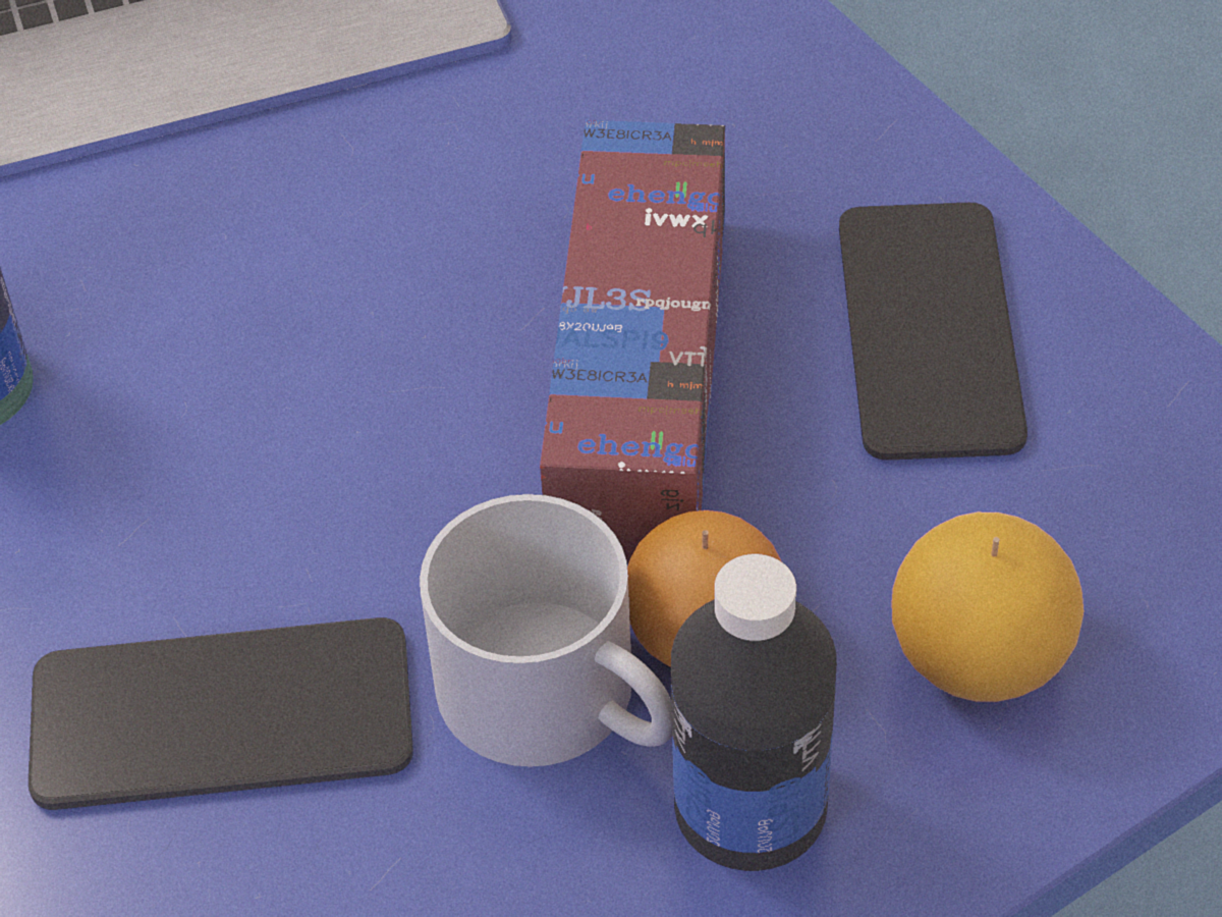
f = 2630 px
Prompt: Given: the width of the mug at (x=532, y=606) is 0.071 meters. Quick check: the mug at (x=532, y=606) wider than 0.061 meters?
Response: yep

